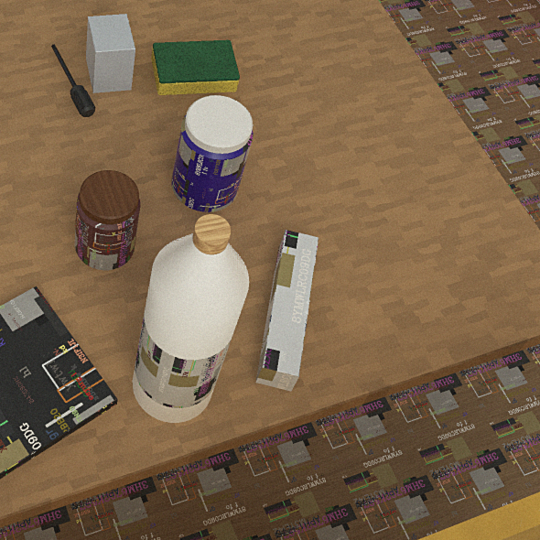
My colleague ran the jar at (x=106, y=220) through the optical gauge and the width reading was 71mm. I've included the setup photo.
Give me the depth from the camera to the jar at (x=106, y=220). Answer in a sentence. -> The jar at (x=106, y=220) has a depth from the camera of 1075mm.
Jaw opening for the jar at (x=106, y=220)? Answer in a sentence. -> Width-wise, the jar at (x=106, y=220) comes in at 71mm.
